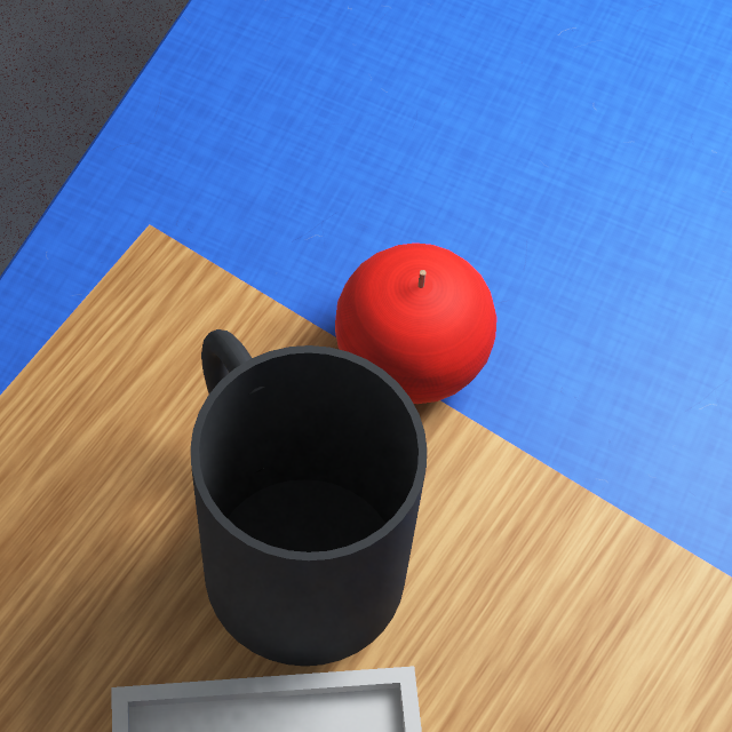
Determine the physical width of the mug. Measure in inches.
About 3 inches
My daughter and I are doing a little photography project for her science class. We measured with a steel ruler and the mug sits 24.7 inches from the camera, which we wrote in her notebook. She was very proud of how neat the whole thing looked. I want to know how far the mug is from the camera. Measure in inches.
24.7 inches
